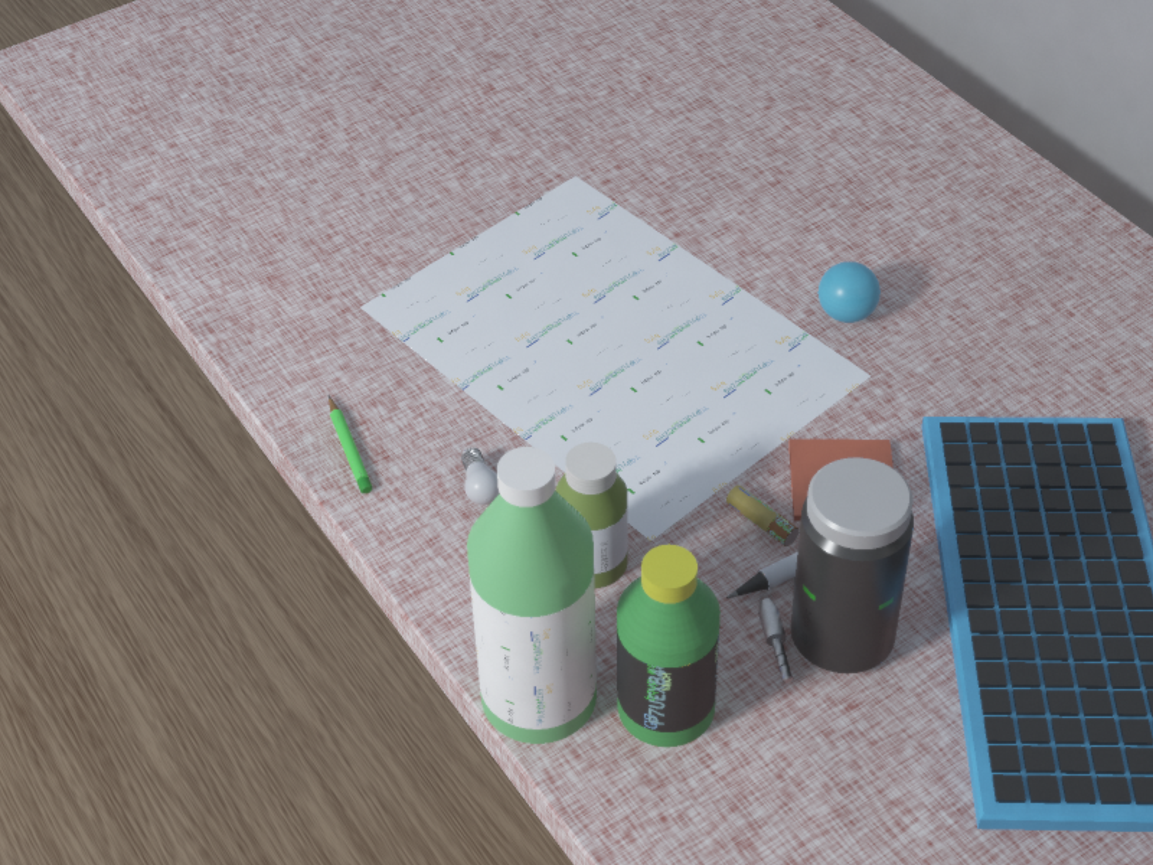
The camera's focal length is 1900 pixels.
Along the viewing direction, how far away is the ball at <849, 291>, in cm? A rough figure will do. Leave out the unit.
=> 131
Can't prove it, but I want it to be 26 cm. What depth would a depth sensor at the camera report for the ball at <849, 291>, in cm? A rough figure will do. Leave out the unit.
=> 131
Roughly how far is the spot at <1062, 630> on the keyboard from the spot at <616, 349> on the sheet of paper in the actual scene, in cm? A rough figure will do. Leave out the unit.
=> 37
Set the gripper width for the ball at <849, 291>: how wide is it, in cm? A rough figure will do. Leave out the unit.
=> 4
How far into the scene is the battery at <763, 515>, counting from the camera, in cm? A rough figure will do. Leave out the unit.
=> 120
